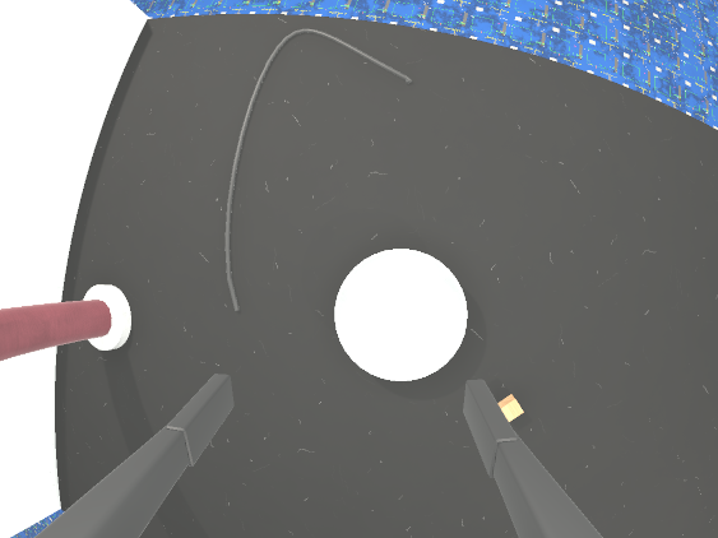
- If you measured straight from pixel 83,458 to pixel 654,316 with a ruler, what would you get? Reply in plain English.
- Going straight from pixel 83,458 to pixel 654,316 covers 83.7 cm.
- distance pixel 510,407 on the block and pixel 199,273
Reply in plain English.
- The Euclidean distance from pixel 510,407 on the block to pixel 199,273 measures 38.1 cm.
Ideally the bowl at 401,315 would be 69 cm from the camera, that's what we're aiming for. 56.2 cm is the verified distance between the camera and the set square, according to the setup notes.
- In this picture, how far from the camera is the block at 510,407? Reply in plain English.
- The block at 510,407 is at a depth of 36.8 cm.
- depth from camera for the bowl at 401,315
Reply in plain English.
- The z-distance from the camera to the bowl at 401,315 is 40.4 cm.
